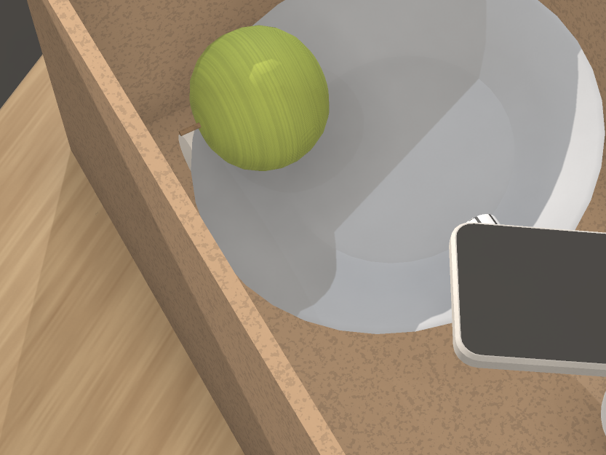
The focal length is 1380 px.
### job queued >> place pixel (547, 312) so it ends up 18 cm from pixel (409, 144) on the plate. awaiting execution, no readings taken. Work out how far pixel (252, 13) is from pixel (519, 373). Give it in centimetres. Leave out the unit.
23.3

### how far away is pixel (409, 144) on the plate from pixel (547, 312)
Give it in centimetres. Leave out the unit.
13.9

